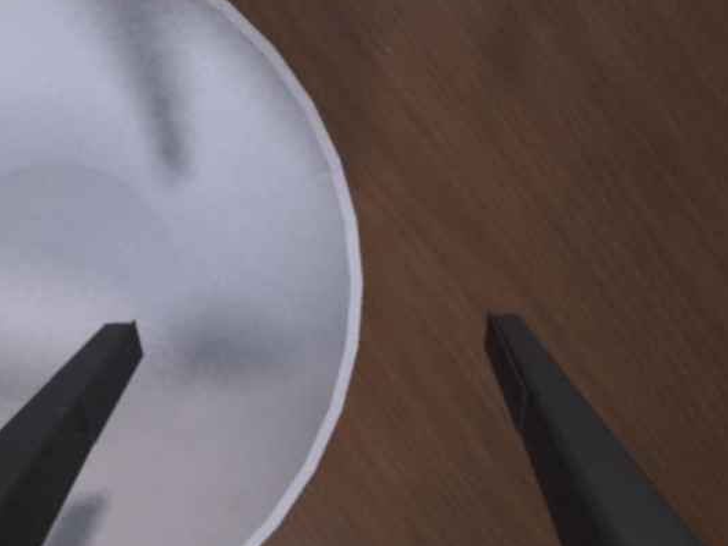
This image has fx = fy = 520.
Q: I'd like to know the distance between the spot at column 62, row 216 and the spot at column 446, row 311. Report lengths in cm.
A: Approximately 13.1 centimetres.
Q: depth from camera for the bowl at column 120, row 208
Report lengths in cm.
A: Approximately 16.6 centimetres.
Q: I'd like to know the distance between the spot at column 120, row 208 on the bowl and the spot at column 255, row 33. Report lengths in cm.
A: Approximately 7.5 centimetres.
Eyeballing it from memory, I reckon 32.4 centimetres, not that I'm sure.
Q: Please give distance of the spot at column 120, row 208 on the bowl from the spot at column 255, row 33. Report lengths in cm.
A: Approximately 7.5 centimetres.
